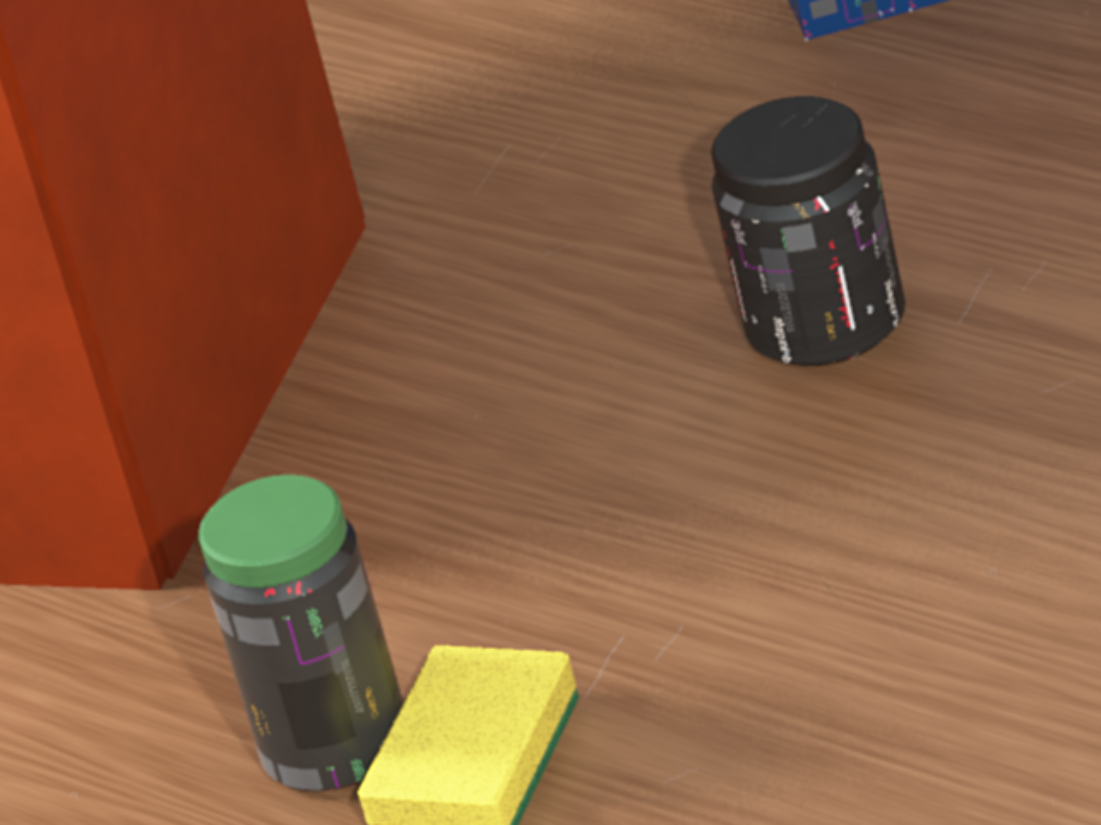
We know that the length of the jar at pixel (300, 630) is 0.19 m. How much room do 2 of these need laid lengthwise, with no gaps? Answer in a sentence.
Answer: That would be 0.38 m.
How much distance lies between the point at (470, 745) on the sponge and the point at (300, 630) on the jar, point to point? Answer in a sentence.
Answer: From the point at (470, 745) on the sponge to the point at (300, 630) on the jar it is 0.12 m.
